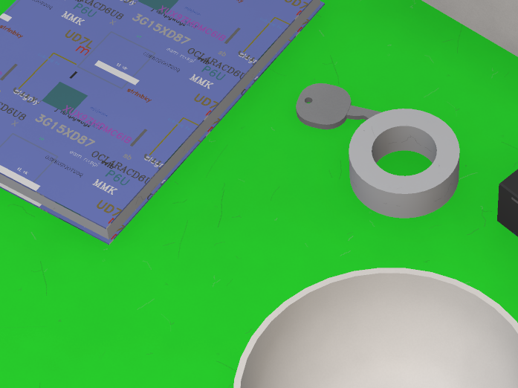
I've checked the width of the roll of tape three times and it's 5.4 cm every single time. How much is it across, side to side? The answer is 5.4 cm.
